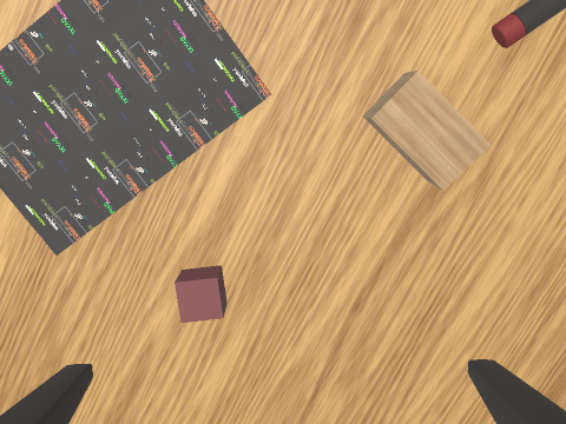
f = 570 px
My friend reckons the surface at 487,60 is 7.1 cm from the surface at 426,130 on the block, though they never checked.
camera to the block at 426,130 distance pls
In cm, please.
35.8 centimeters

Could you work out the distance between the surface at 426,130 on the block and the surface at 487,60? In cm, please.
7.7 centimeters

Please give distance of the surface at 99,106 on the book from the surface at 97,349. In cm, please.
18.2 centimeters

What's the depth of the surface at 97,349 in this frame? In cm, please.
43 centimeters

